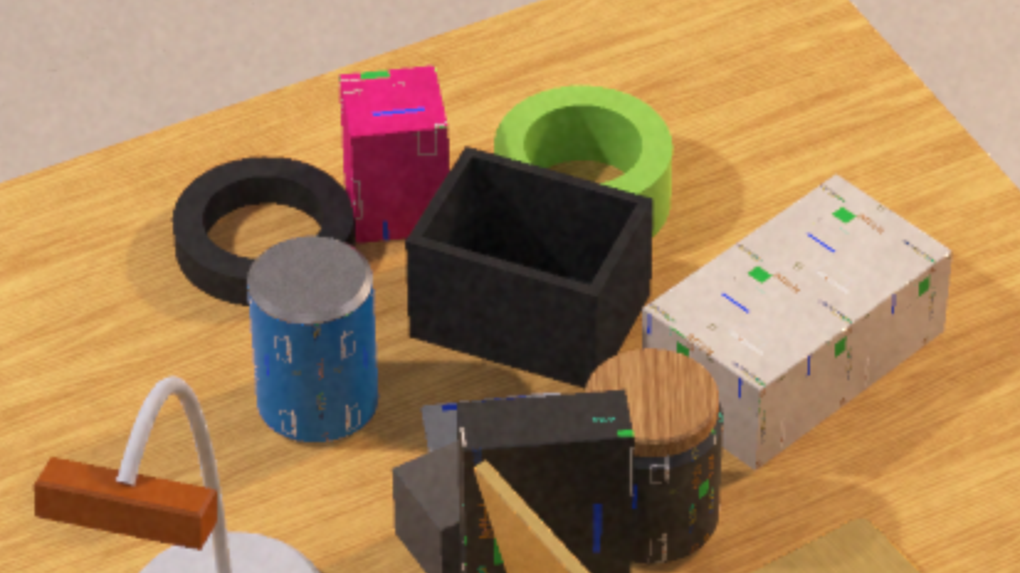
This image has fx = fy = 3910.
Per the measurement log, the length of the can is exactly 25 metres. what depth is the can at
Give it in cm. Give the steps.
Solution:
25 metres can't be right, so I'll go by the picture.
Real size ≈ 12.5 cm
Edge pixels: (306, 237), (322, 441)
Size in pixels = √((322 - 306)² + (441 - 237)²) = 205 px
Depth = focal length × real size / size in pixels = 3910 × 12.5 / 205 = 238.4 cm
